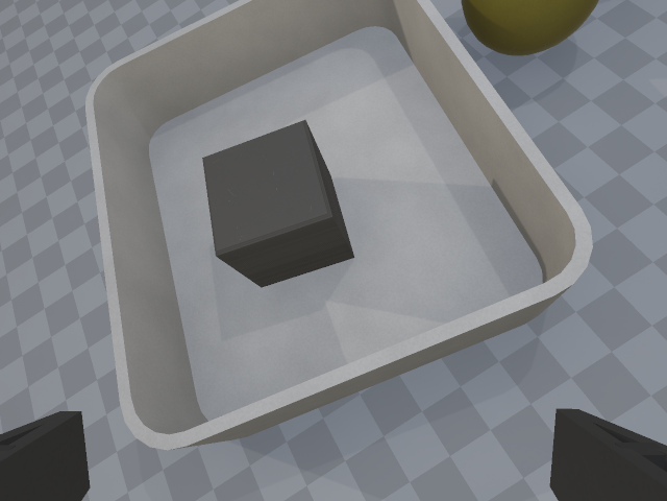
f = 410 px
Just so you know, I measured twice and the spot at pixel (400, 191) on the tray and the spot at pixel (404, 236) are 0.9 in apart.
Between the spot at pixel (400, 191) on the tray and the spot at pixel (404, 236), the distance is 0.9 in.
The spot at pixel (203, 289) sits 7.7 in from the camera.
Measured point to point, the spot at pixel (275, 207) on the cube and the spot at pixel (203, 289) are 2.8 in apart.
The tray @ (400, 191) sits 7.5 in from the camera.
